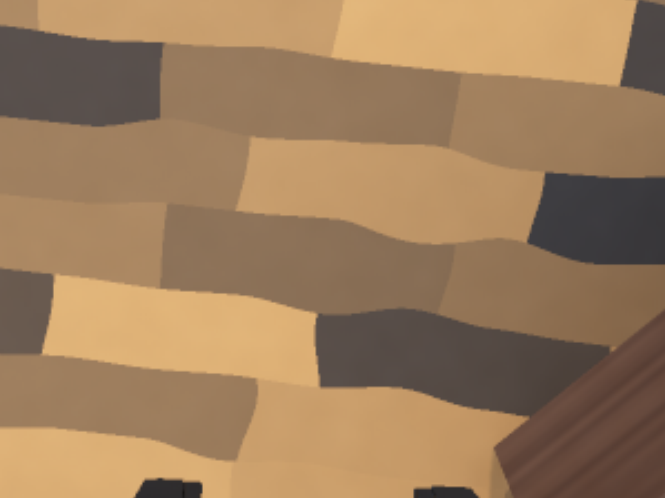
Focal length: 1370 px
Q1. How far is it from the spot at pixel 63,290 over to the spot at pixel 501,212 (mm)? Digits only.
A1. 50

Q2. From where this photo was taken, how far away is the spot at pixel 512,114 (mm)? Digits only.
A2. 152

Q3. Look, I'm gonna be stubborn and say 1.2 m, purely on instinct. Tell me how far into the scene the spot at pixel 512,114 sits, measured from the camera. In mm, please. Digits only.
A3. 152

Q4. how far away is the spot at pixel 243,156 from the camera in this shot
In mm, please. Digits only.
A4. 151

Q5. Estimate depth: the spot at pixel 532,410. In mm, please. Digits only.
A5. 163

